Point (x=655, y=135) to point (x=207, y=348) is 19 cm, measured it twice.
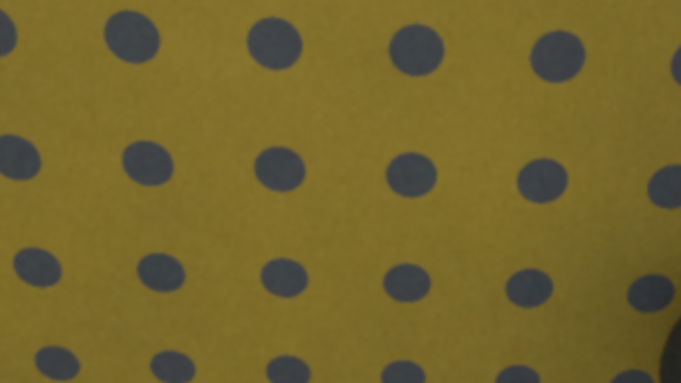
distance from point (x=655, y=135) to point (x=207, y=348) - 19 cm
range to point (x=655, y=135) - 24 cm
